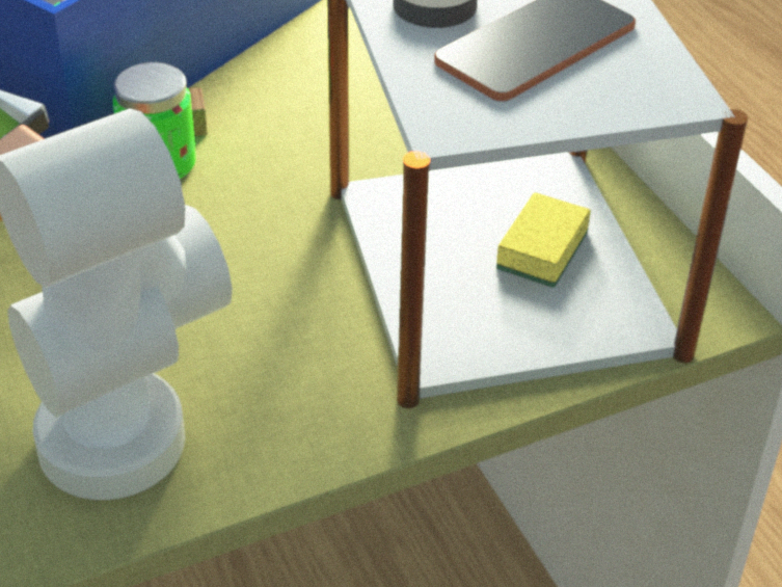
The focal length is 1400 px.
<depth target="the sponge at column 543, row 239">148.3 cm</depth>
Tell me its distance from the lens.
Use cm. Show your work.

Distance from the camera = 148.3 cm (from the question)
Answer: 148.3 cm
